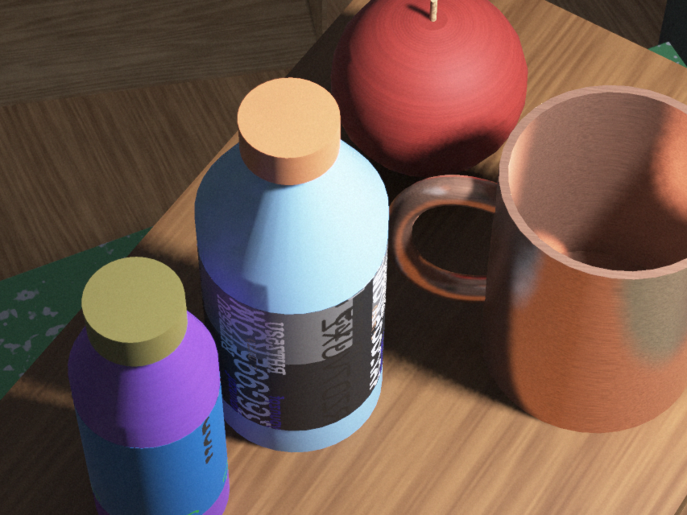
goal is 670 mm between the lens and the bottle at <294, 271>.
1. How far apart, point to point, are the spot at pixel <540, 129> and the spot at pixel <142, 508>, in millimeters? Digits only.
179
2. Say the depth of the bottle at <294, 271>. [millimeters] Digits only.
594
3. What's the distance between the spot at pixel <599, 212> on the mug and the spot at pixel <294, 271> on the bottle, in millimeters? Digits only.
153
